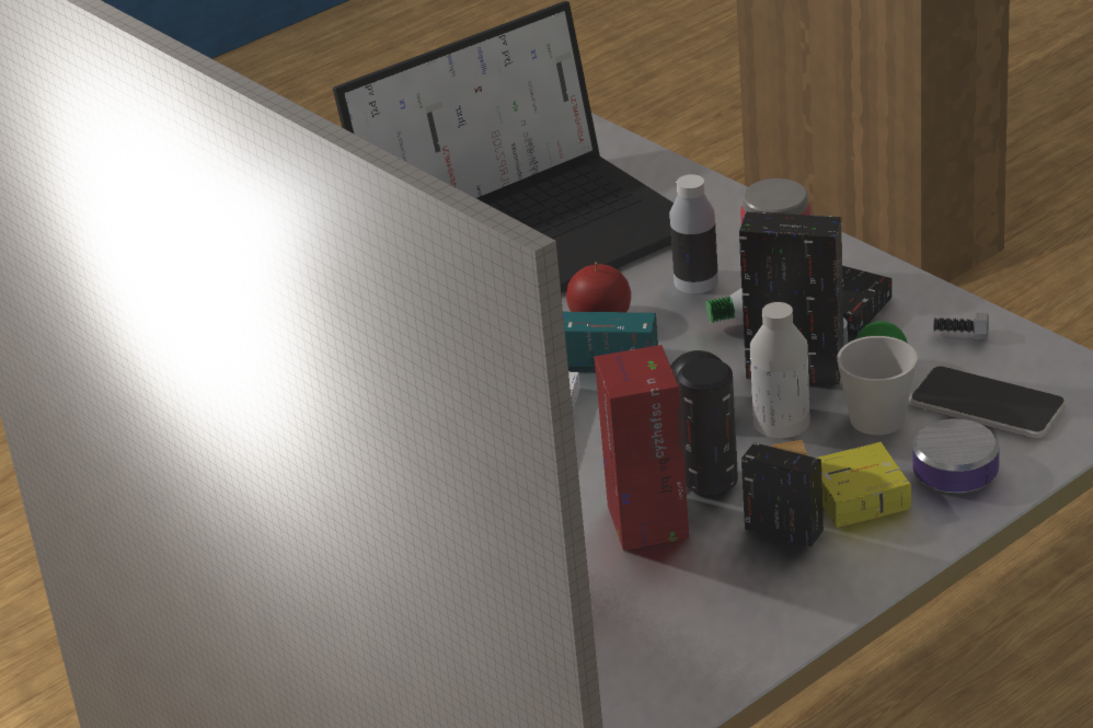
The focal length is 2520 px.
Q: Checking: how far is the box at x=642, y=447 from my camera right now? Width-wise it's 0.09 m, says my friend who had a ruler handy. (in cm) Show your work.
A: Actual size = 9.0 cm (given)
Edge pixels: (602, 451), (683, 444)
Size in the image = sqrt((683 - 602)^2 + (451 - 444)^2) = 81 px
Distance = focal length * actual size / size in the image = 2520 * 9.0 / 81 = 280.0 cm
